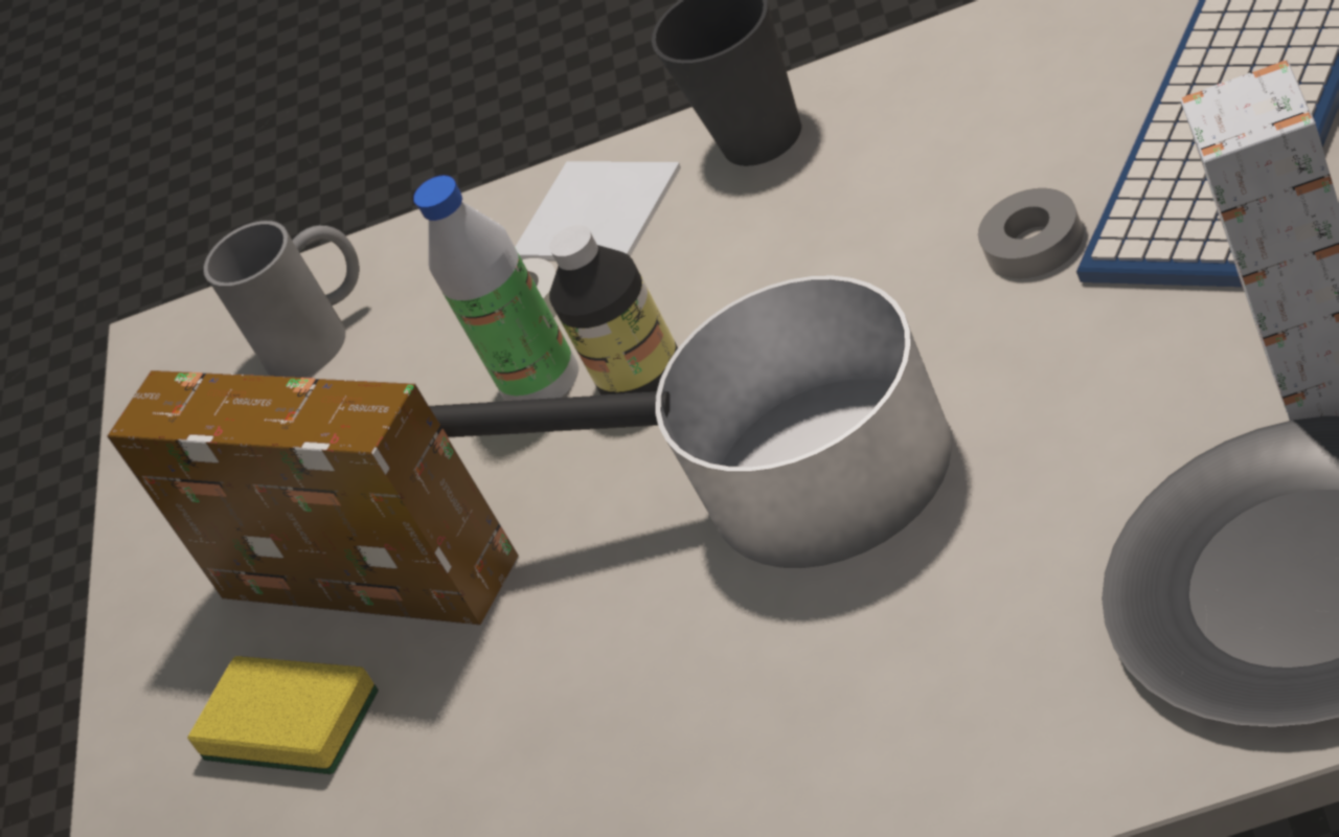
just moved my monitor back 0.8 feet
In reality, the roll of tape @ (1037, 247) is 0.2 feet wide.
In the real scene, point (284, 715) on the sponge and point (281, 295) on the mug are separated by 1.2 feet, point to point.
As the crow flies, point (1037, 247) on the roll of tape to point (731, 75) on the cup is 0.9 feet.
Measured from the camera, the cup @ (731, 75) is 6.9 feet away.
